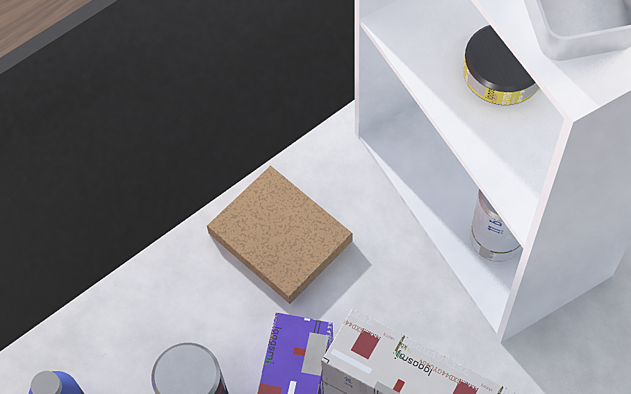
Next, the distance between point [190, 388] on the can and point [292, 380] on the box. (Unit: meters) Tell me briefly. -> Somewhere around 0.113 m.
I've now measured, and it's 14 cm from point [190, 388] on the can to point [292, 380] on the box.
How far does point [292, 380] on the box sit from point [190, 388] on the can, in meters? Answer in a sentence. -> I get 0.14 m.
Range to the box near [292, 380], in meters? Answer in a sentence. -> That's 1.638 m.
